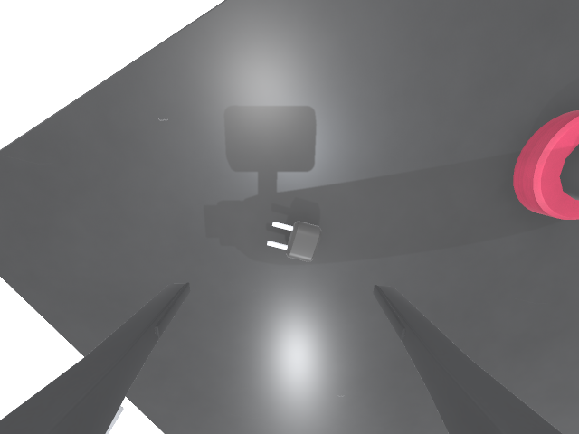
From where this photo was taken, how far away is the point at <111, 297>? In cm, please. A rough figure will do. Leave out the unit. 23
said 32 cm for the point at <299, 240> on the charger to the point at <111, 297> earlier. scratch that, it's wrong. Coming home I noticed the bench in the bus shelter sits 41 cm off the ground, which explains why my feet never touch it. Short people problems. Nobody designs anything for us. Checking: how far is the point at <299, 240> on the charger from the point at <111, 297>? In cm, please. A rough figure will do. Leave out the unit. 20
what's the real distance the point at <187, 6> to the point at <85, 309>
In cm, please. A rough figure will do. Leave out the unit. 91
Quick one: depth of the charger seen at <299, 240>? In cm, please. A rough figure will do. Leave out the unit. 20
